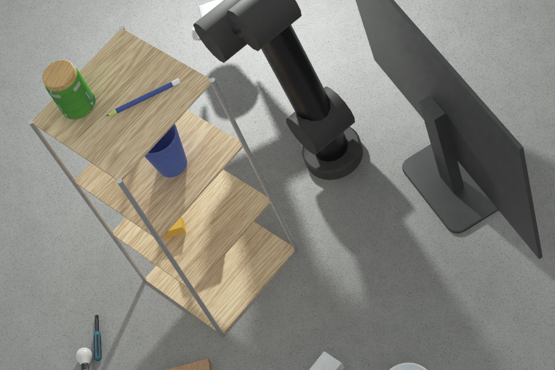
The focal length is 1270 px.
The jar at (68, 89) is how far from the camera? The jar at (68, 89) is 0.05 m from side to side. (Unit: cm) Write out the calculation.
Physical size ≈ 5.0 cm (as stated)
Edge pixels: (53, 99), (84, 79)
Size in pixels = sqrt((84 - 53)^2 + (99 - 79)^2) = 37 px
Distance from the camera = focal length * physical size / size in pixels = 1270 * 5.0 / 37 = 171.6 cm
